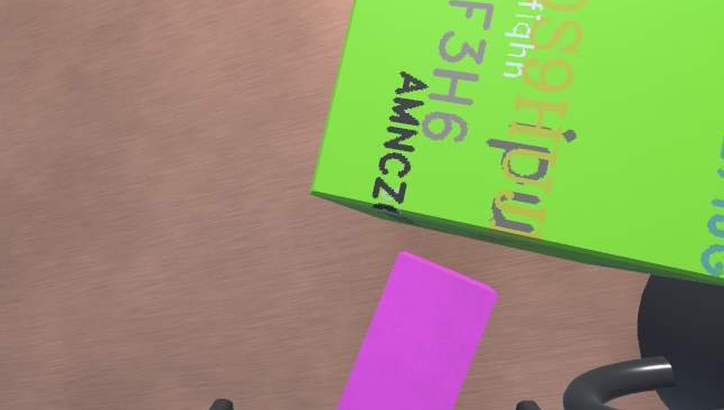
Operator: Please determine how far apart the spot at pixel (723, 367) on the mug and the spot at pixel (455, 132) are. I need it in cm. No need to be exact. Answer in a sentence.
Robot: Measured in 3D, the distance from the spot at pixel (723, 367) on the mug to the spot at pixel (455, 132) is 10 centimetres.
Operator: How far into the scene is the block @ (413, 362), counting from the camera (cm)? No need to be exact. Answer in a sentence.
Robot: The depth of the block @ (413, 362) is 15 centimetres.
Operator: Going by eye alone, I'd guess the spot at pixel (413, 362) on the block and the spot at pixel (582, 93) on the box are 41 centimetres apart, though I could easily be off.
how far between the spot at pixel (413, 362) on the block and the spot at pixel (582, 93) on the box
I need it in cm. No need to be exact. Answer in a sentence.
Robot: A string stretched from the spot at pixel (413, 362) on the block to the spot at pixel (582, 93) on the box would measure 11 centimetres.
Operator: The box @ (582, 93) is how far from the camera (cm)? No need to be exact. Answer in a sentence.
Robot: The z-distance from the camera to the box @ (582, 93) is 8 centimetres.
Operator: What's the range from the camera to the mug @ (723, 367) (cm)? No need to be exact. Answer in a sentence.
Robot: The camera sees the mug @ (723, 367) at a depth of 12 centimetres.
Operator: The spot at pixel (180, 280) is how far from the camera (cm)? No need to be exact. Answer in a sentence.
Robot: Seen from the camera, the spot at pixel (180, 280) lies at a depth of 20 centimetres.
